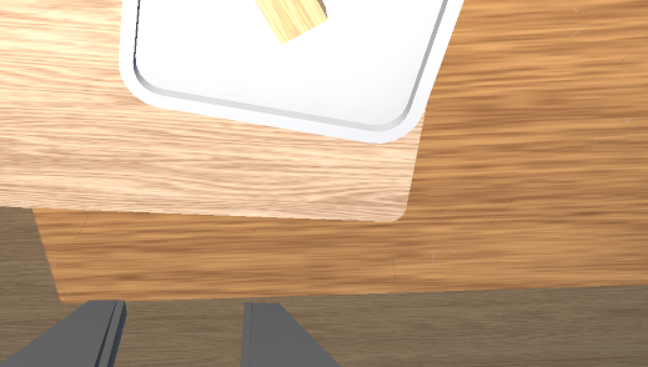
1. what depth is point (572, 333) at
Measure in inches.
55.7 in
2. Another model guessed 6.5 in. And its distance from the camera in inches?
55.7 in
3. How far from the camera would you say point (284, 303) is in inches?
52.1 in
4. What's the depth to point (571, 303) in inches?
53.7 in
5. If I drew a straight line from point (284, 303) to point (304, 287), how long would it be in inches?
35.4 in
